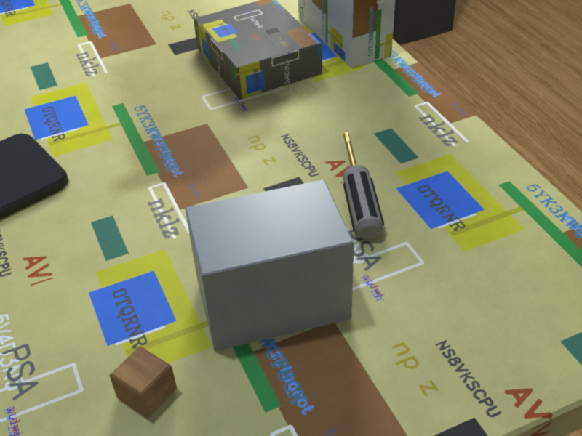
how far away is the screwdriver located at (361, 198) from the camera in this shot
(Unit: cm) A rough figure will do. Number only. 46
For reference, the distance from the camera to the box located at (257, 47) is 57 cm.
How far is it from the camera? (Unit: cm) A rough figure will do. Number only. 57
